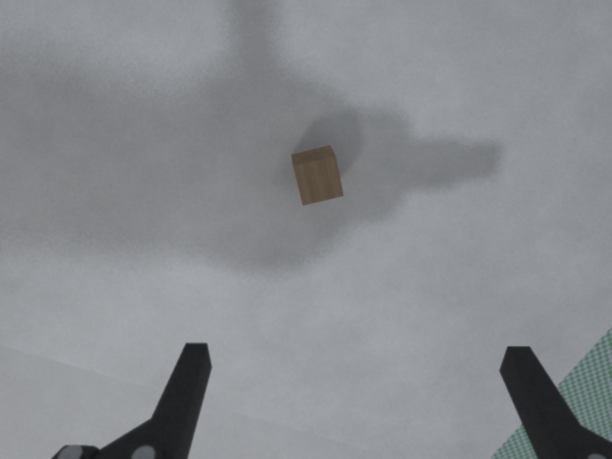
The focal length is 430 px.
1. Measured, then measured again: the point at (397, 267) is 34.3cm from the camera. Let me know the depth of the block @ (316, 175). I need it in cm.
27.6
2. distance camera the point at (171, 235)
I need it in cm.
31.7
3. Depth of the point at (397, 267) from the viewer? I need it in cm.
34.3
